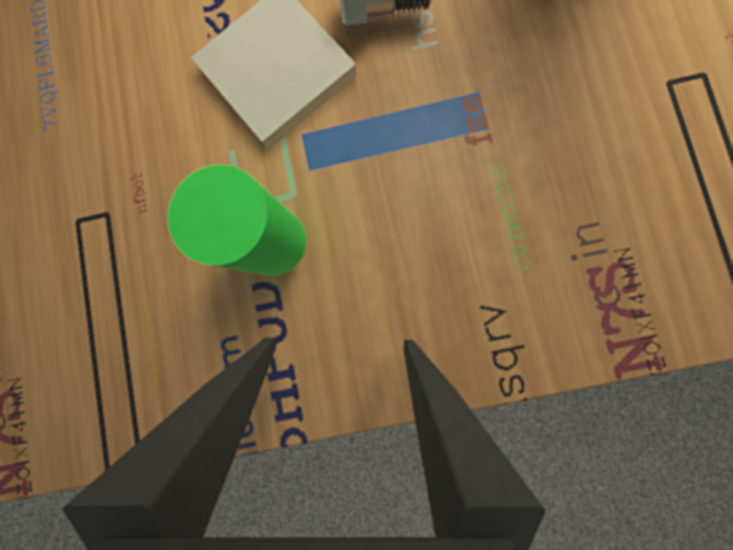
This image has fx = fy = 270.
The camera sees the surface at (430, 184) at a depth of 0.164 meters.
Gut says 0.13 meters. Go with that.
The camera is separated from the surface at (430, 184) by 0.164 meters.
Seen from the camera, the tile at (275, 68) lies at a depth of 0.165 meters.
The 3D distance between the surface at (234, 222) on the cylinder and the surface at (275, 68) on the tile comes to 0.122 meters.
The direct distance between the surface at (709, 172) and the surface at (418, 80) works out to 0.18 meters.
